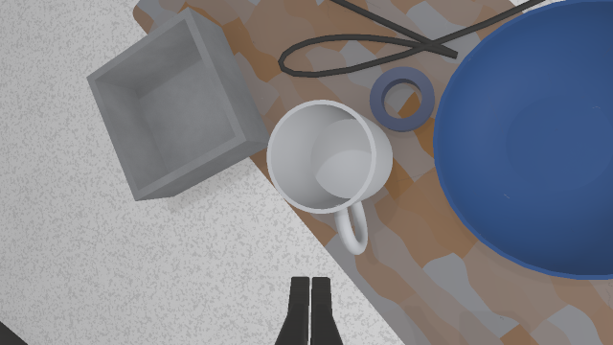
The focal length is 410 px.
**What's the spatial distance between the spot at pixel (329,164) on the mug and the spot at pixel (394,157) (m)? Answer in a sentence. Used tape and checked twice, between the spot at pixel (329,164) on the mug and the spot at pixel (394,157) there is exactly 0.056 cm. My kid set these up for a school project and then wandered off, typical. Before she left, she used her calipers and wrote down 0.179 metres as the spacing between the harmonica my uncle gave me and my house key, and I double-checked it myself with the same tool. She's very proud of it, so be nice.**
0.056 cm can't be right. It looks like about 0.056 metres.

